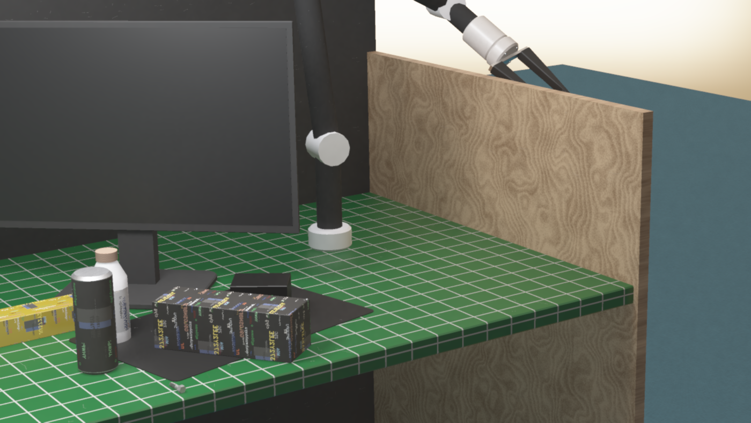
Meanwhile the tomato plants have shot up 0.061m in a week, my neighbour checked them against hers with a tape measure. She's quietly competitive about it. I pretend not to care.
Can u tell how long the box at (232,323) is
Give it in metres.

0.21

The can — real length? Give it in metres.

0.14

